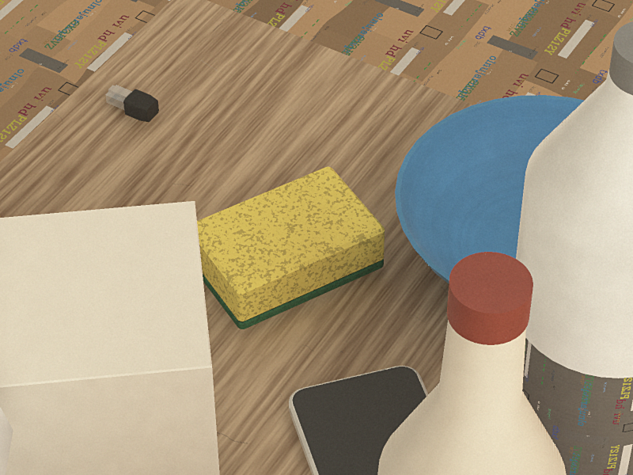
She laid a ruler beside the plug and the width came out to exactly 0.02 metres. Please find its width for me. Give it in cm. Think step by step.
Physical size ≈ 2.0 cm (given)
So the width is 2.0 cm.
